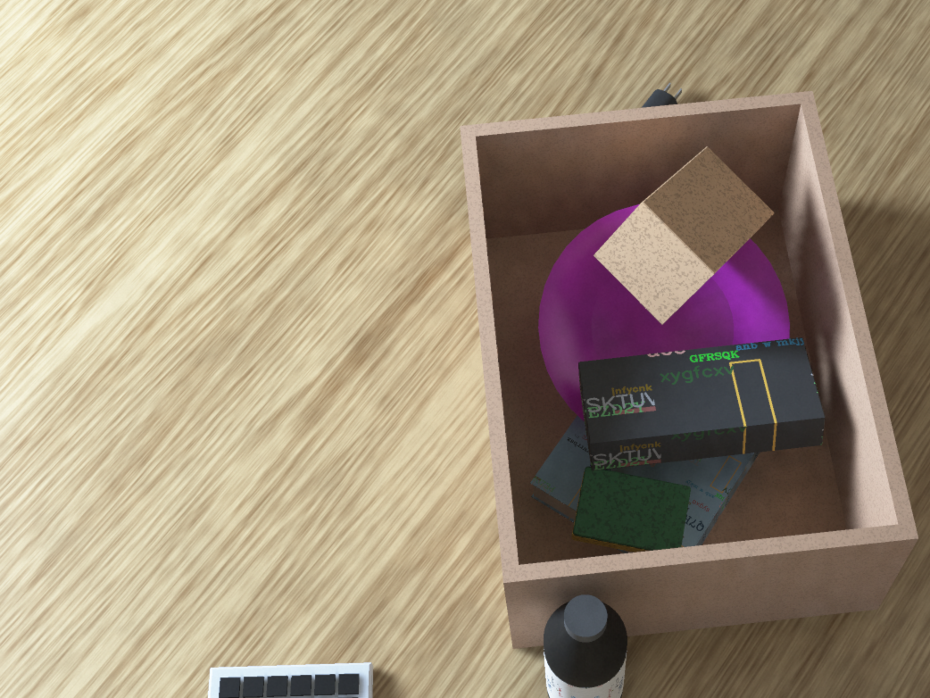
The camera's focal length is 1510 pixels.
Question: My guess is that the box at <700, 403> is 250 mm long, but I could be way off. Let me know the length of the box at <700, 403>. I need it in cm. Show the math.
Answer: Distance: about 120.0 cm
Opposite edges: (584, 416), (817, 390)
Span in pixels = sqrt((817 - 584)^2 + (416 - 390)^2) = 234 px
Physical span = distance * span in pixels / focal length = 120.0 * 234 / 1510 = 18.6 cm
